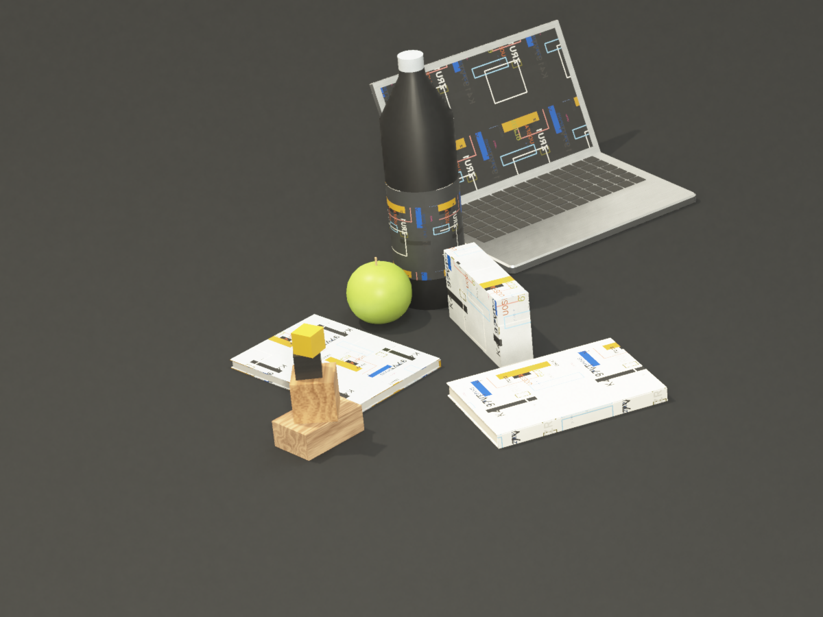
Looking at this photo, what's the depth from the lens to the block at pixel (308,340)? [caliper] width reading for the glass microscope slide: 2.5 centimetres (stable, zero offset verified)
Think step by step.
True size ≈ 3.5 cm
Opposite edges: (292, 342), (324, 338)
Apparent size = √((324 - 292)² + (342 - 338)²) = 32 px
Focal length ≈ 2710 px
Depth = focal length · true size / apparent size = 2710 · 3.5 / 32 = 296.4 cm
